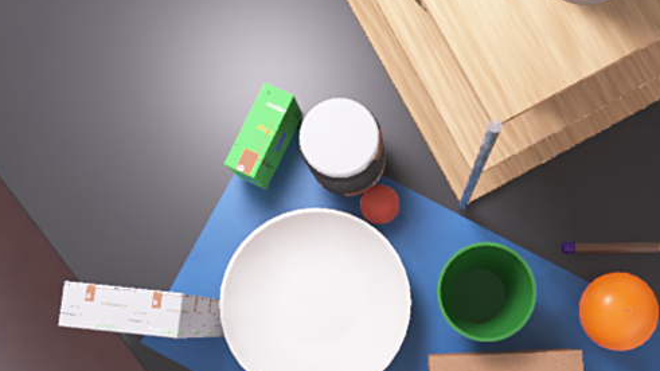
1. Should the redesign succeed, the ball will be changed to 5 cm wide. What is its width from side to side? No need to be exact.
approximately 4 cm
